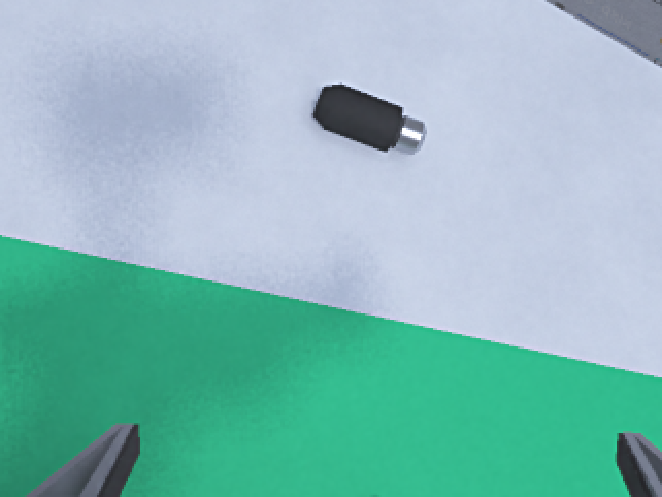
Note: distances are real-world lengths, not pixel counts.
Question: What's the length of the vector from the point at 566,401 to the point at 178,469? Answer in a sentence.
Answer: The direct distance between the point at 566,401 and the point at 178,469 works out to 17.1 centimeters.

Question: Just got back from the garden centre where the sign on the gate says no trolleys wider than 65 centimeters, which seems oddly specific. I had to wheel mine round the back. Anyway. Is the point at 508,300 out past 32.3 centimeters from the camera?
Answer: yes

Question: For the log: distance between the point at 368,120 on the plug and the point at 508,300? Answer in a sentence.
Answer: Measured in 3D, the distance from the point at 368,120 on the plug to the point at 508,300 is 10.5 centimeters.

